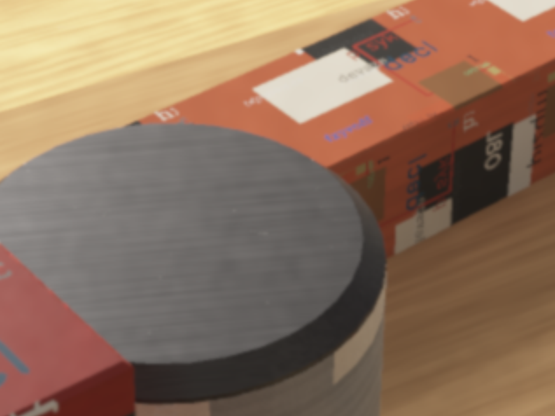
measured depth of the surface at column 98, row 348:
245 millimetres
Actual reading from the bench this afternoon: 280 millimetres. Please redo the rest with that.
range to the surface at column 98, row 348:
280 millimetres
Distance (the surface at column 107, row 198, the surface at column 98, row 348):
172 millimetres
